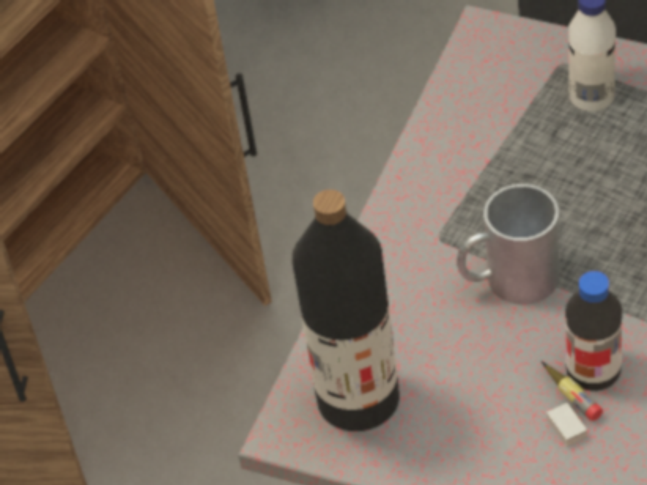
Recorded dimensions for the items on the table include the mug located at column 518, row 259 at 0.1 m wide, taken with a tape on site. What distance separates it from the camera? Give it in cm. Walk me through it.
True size = 10.0 cm (given)
Opposite edges: (463, 244), (558, 244)
Apparent size = 558 - 463 = 95 px
Focal length ~ 2090 px
Distance = focal length * true size / apparent size = 2090 * 10.0 / 95 = 220.0 cm
